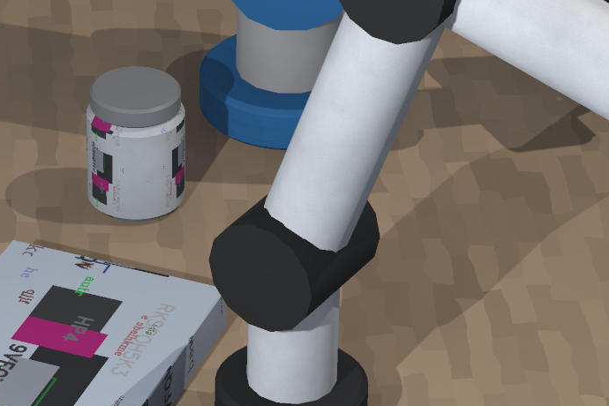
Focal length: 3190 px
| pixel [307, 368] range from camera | 2.04 meters |
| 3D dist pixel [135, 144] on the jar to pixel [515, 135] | 0.32 meters |
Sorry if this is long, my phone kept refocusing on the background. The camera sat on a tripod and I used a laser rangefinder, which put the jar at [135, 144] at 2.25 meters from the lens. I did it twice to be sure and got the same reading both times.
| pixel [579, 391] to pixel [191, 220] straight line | 0.33 meters |
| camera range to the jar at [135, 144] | 2.25 meters |
